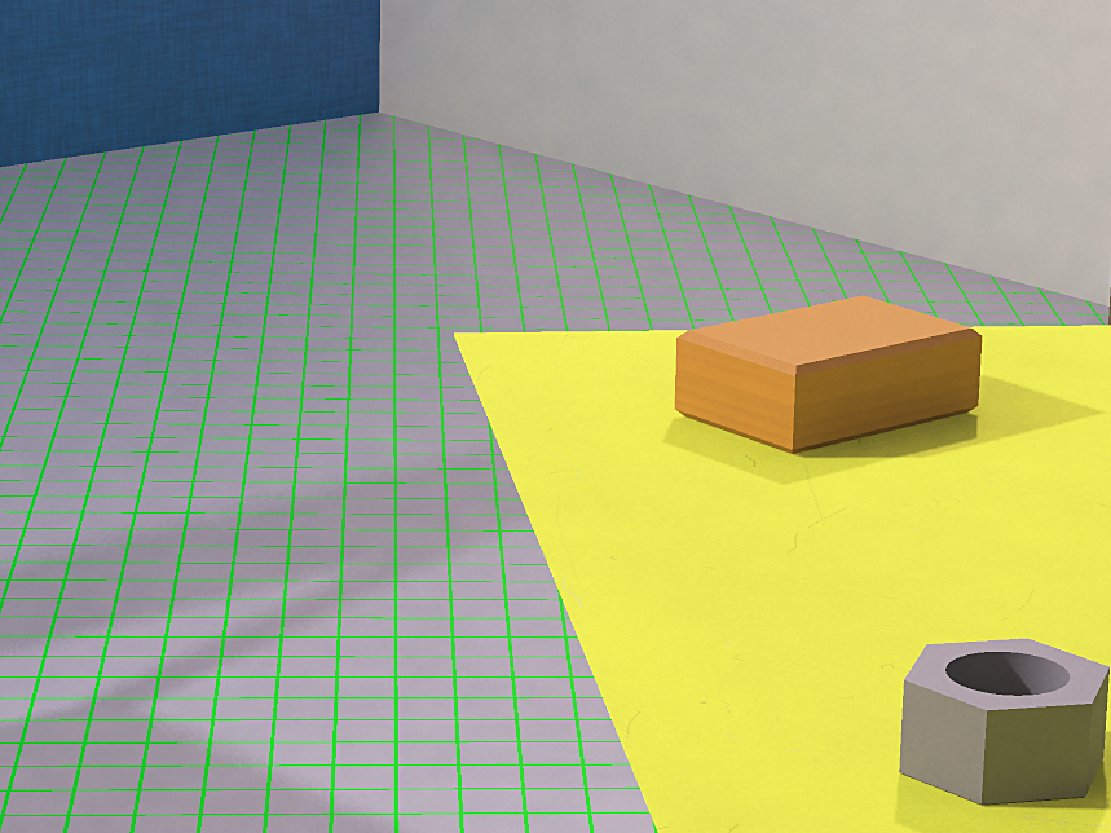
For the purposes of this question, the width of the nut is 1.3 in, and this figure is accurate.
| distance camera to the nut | 22.5 in |
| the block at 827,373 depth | 29.8 in |
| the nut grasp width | 1.3 in |
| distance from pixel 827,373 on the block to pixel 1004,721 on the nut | 7.7 in |
